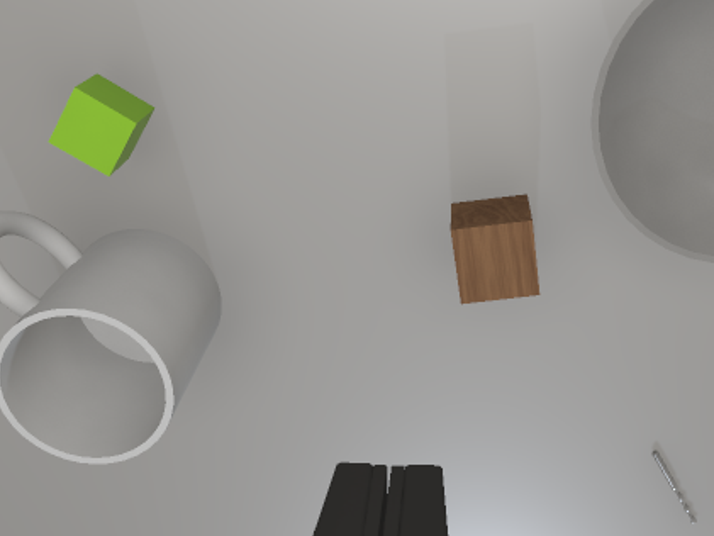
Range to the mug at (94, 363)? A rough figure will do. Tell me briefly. About 46 cm.
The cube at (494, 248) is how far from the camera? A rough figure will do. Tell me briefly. 40 cm.
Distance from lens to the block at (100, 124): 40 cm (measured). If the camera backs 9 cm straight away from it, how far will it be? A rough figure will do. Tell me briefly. It works out to 49 cm.
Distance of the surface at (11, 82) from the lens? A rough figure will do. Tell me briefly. That's 42 cm.
